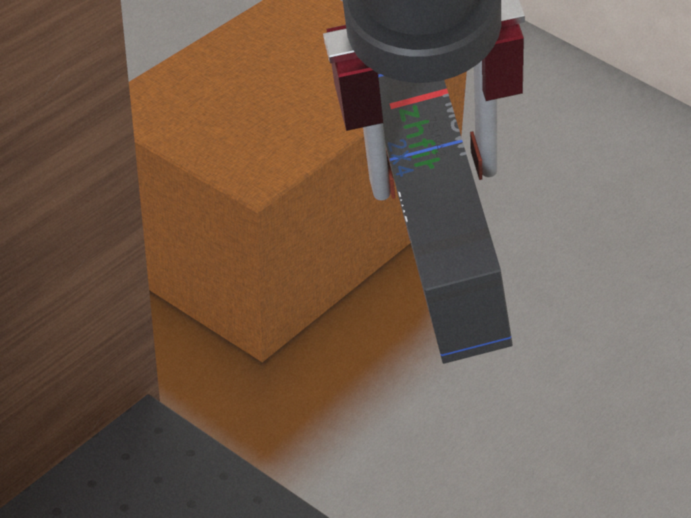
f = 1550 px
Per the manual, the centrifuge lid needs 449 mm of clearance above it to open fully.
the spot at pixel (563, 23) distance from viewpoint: 3239 mm.
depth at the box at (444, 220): 818 mm.
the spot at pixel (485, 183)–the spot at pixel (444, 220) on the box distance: 2103 mm.
